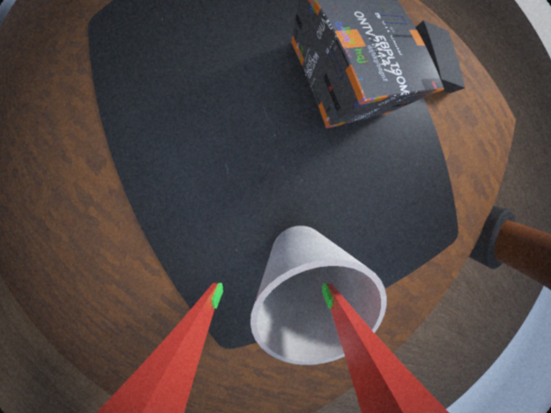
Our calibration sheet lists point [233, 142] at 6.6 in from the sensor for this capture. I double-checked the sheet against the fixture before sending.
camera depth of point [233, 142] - 6.6 in
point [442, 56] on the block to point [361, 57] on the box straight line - 6.1 in
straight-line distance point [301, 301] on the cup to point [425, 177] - 6.6 in
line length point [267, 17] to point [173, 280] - 10.8 in
